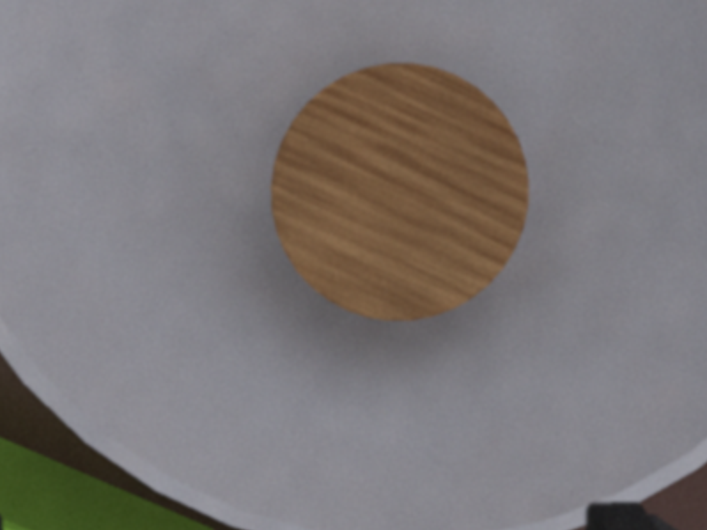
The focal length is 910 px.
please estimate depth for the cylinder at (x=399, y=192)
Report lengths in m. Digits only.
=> 0.153
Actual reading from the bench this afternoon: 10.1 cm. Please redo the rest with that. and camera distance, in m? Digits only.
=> 0.101
